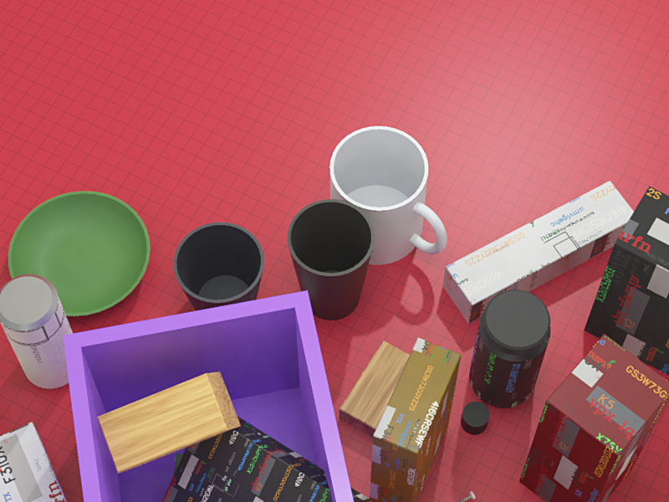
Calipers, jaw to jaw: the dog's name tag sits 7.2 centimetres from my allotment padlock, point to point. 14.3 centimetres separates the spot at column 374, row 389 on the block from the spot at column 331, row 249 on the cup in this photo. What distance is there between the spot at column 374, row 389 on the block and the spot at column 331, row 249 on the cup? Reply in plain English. I get 14.3 centimetres.
